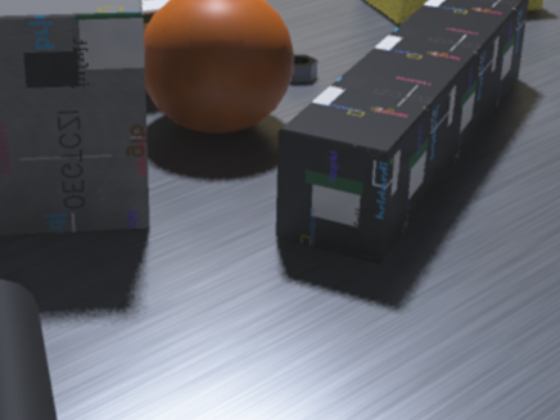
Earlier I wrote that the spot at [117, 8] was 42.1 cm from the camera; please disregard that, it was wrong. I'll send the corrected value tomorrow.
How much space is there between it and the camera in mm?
346 millimetres

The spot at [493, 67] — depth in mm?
463 millimetres

